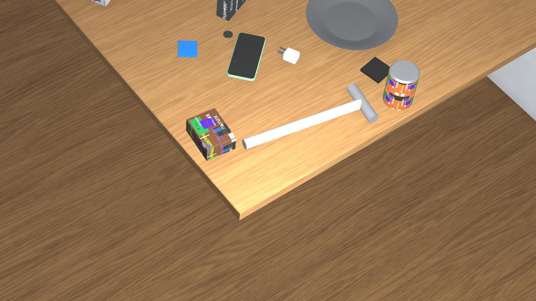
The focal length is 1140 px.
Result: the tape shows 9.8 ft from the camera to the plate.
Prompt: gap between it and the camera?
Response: 9.8 ft

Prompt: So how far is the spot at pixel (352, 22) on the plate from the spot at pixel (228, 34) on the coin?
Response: approximately 1.1 ft

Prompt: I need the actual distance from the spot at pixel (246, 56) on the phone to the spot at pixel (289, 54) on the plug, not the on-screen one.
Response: approximately 0.4 ft

